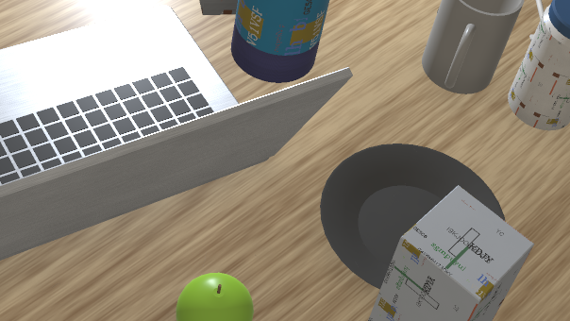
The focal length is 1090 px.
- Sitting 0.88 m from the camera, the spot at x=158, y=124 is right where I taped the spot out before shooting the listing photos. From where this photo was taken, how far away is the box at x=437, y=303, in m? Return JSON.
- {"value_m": 0.66}
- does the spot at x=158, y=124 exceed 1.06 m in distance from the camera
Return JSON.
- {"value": false}
